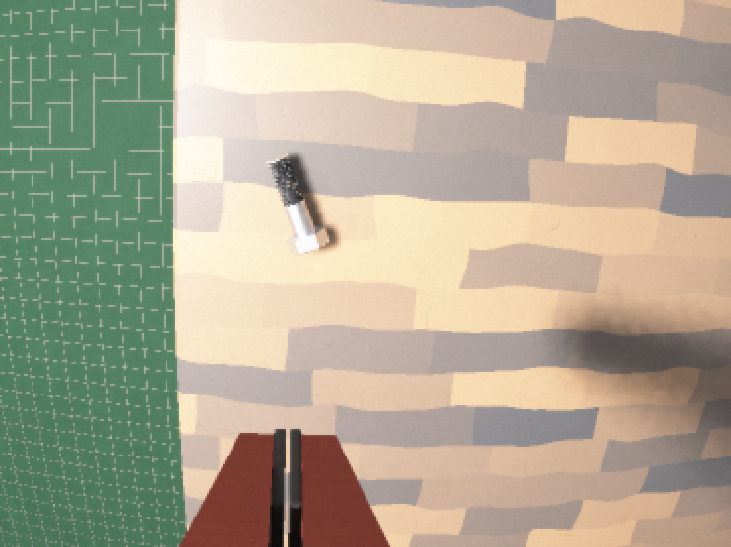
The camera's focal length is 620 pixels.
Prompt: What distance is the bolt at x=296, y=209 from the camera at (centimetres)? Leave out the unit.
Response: 20.5

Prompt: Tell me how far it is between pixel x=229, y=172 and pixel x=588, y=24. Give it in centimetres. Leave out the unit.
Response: 14.1

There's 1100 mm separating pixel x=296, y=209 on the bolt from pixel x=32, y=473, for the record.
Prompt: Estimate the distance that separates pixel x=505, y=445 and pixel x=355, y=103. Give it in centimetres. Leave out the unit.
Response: 15.4

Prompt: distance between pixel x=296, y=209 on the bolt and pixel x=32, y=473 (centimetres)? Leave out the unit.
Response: 110

